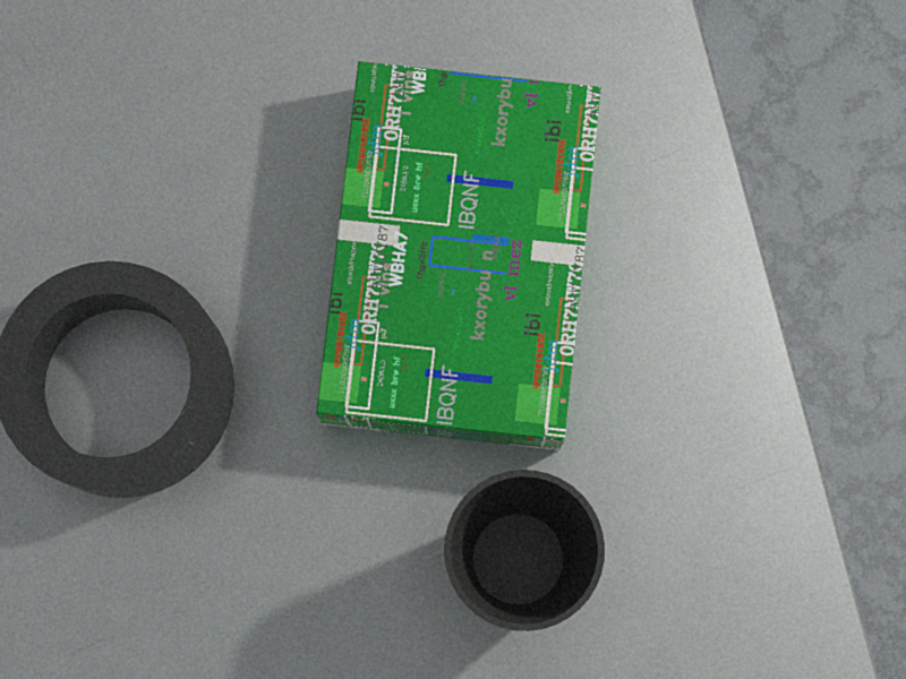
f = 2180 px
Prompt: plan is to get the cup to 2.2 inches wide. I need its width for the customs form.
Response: 2.7 inches or so.

